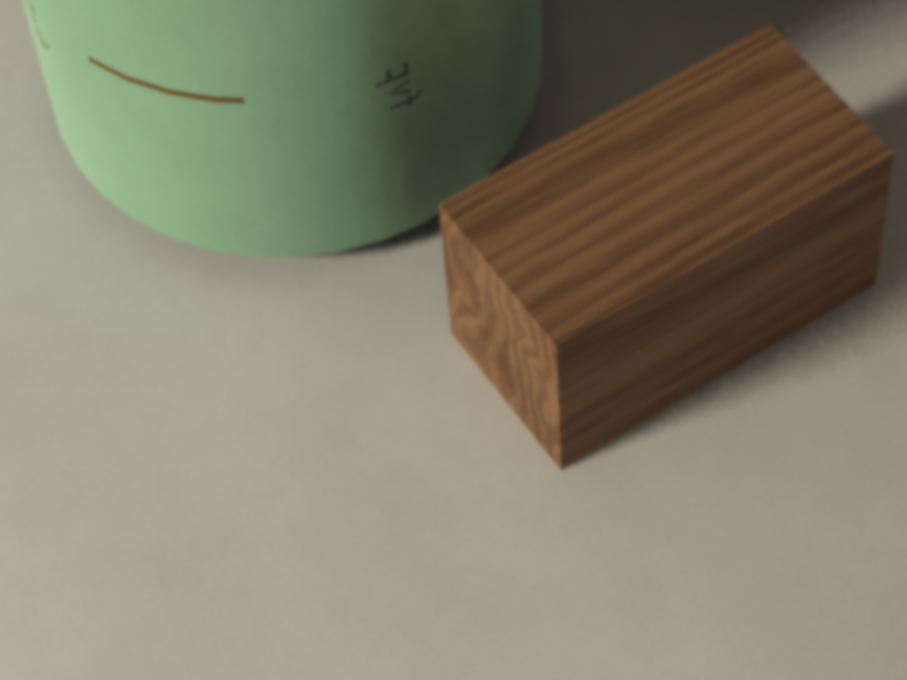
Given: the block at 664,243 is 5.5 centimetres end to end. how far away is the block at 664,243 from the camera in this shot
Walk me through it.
Real span = 5.5 cm, as given
Edges: (469, 355), (863, 121)
Span in pixels = √((863 − 469)² + (355 − 121)²) = 458 px
Focal length ≈ 2560 px
Distance = focal length × real span ÷ span in pixels = 2560 × 5.5 ÷ 458 = 30.7 cm
